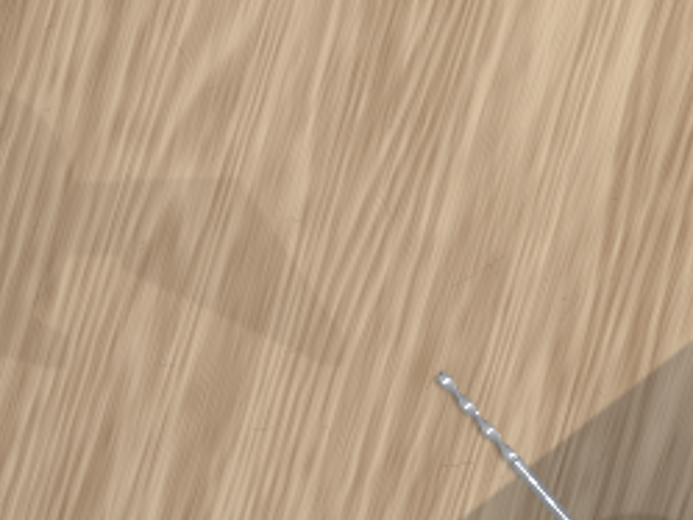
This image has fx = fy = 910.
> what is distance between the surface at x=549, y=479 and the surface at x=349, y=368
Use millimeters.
74
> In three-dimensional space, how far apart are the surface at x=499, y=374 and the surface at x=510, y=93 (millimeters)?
89
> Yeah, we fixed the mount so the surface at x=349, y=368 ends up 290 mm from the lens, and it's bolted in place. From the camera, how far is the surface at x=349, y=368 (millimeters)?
290
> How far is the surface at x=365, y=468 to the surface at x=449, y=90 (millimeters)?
123
